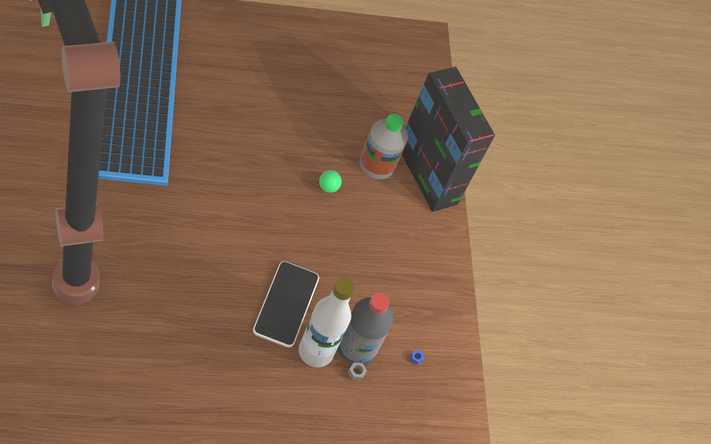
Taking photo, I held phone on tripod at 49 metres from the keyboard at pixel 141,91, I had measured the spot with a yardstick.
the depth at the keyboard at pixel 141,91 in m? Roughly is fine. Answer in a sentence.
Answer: 49 metres can't be right. It looks like about 2.3 metres.
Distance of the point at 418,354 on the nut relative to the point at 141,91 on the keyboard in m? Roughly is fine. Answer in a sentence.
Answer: That's roughly 0.7 metres.
